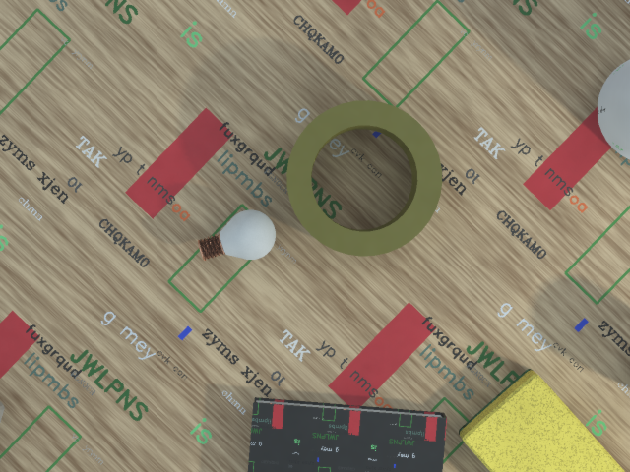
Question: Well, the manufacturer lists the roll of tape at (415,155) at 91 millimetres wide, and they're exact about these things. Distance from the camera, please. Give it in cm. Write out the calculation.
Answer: Actual size = 9.1 cm (given)
Edge pixels: (286, 177), (441, 177)
Size in pixels = 441 - 286 = 155 px
Focal length ≈ 1180 px
Distance from the camera = focal length * actual size / size in pixels = 1180 * 9.1 / 155 = 69.3 cm
